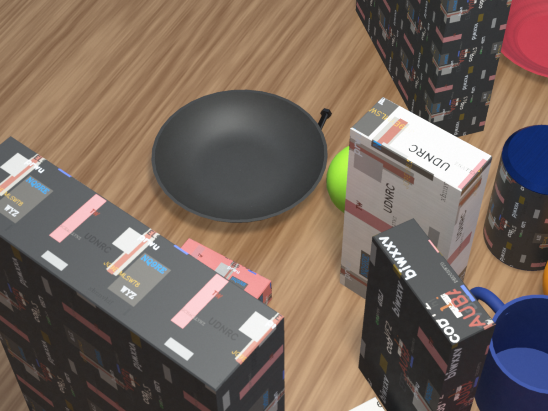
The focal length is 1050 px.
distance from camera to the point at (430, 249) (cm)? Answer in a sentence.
I'd say 68.7 cm.
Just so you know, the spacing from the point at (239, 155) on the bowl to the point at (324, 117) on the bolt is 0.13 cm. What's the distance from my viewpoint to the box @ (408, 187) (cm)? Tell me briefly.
73.2 cm or so.
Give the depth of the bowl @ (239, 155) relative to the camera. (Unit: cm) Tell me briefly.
Roughly 96.8 cm.
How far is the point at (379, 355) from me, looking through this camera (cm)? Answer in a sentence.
The camera is 77.3 cm from the point at (379, 355).
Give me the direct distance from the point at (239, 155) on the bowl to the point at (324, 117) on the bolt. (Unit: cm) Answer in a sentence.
I think there's been a mix-up: it looks like 9.2 cm, not 0.13 cm.
